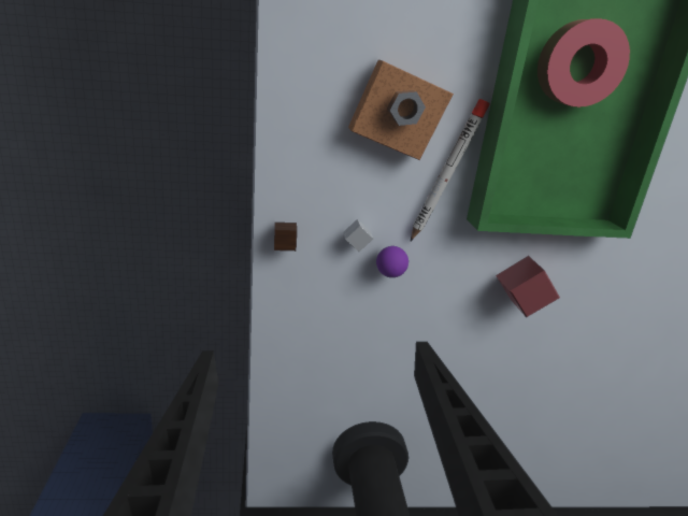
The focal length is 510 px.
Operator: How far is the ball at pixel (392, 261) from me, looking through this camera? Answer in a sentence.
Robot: The ball at pixel (392, 261) sits about 0.485 metres away.
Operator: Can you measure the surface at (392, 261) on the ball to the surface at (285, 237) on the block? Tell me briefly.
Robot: ~0.105 metres
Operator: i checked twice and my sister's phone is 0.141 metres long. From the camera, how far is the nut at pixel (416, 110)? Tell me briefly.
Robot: Somewhere near 0.426 metres.
